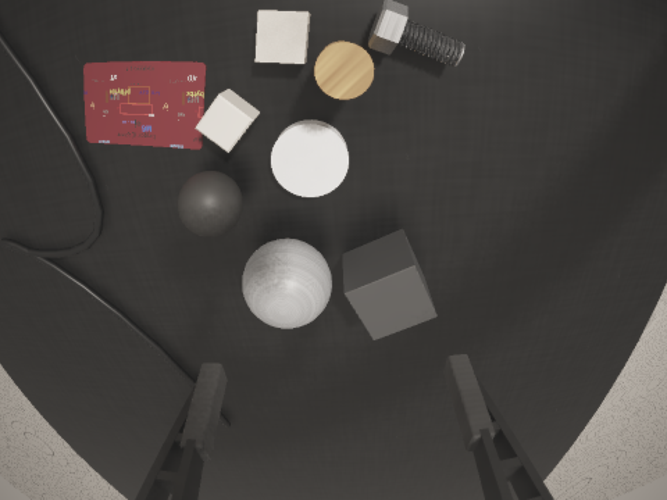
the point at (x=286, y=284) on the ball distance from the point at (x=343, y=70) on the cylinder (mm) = 117
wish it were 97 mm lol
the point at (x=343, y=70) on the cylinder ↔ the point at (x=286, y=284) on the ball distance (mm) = 117
